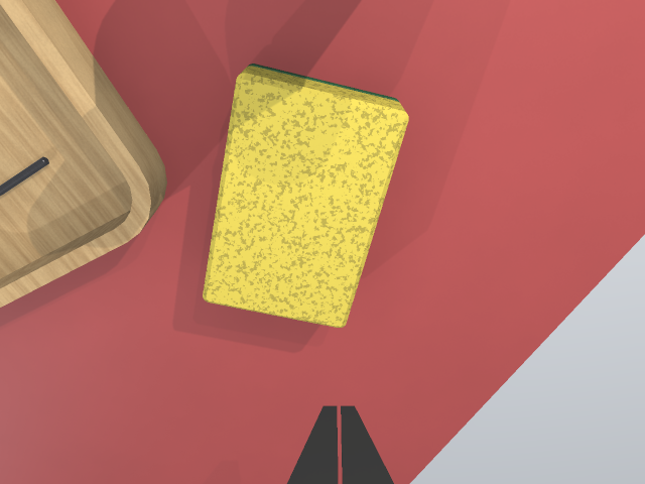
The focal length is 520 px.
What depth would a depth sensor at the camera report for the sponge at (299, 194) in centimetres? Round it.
21cm
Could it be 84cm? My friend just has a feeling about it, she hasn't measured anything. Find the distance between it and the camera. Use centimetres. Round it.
21cm
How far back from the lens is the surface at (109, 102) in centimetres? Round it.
21cm
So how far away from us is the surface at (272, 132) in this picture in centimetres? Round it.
19cm
